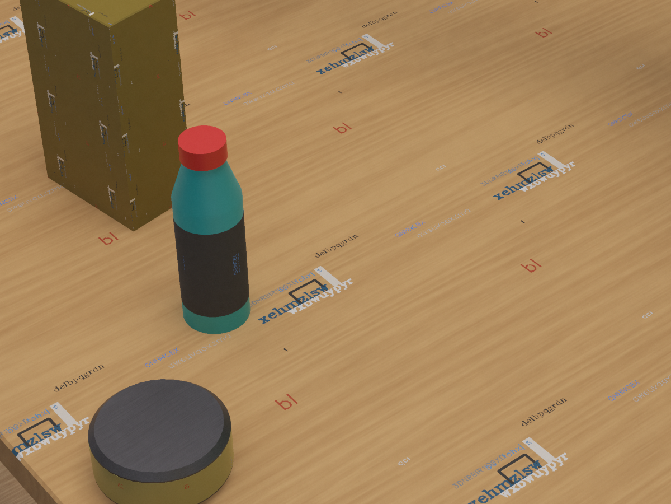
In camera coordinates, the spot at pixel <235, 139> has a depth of 50.8 inches.
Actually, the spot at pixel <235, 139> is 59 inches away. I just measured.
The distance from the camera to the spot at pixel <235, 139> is 59 inches.
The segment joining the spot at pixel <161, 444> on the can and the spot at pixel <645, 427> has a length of 13.6 inches.
